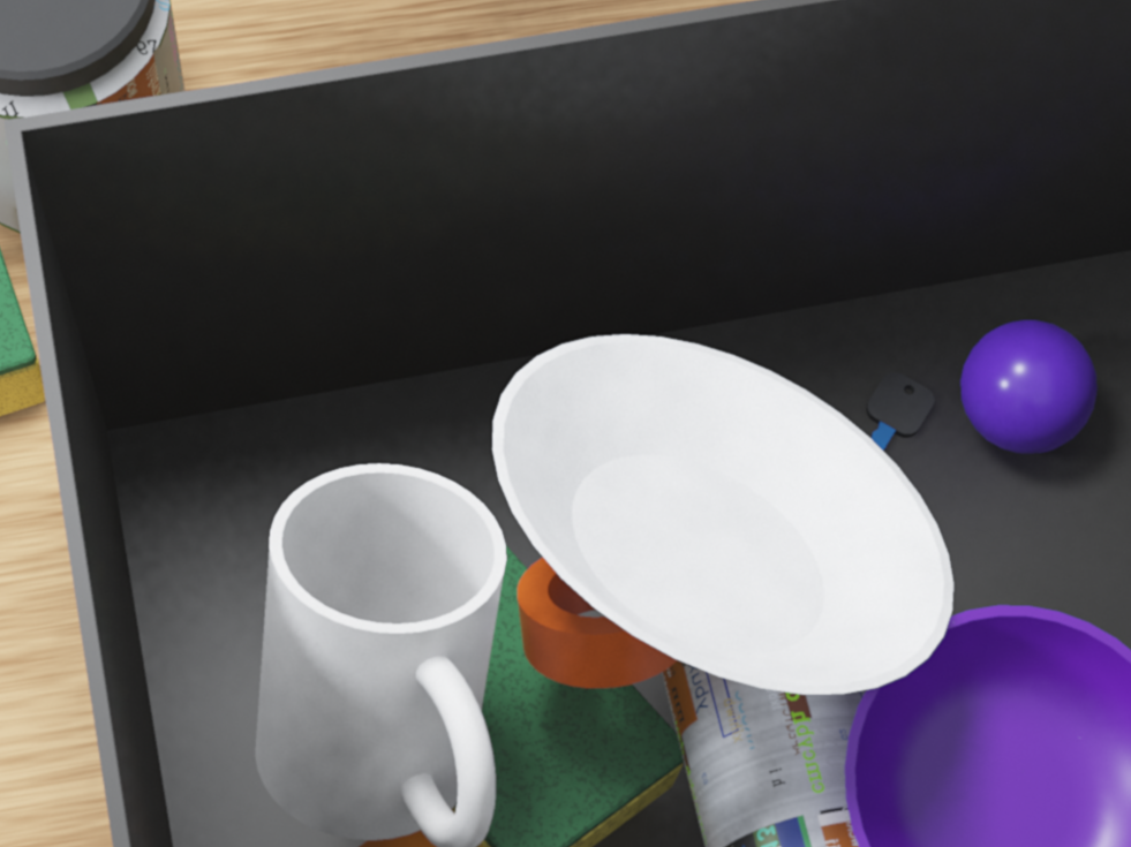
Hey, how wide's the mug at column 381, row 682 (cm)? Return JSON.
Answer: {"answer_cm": 6.3}
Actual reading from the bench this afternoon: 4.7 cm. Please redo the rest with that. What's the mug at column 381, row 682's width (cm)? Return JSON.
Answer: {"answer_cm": 4.7}
